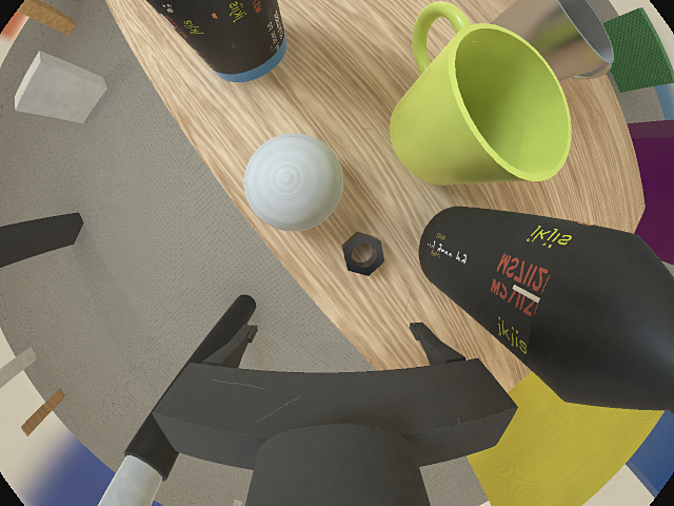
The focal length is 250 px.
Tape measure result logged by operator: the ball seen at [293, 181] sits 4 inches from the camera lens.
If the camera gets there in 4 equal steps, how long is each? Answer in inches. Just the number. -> 1
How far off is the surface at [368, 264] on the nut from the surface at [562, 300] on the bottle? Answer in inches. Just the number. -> 5
